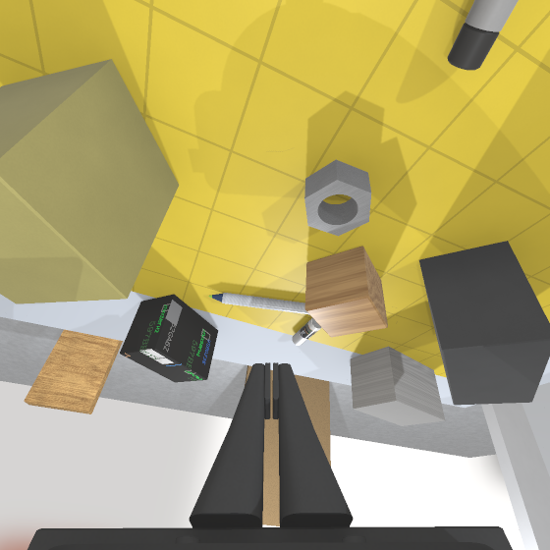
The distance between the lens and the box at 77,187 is 12.8 centimetres.
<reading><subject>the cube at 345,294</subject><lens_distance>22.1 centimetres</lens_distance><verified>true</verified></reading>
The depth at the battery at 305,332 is 33.6 centimetres.
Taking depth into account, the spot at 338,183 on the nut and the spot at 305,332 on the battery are 19.9 centimetres apart.
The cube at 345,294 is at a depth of 22.1 centimetres.
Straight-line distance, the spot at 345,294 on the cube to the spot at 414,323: 14.7 centimetres.
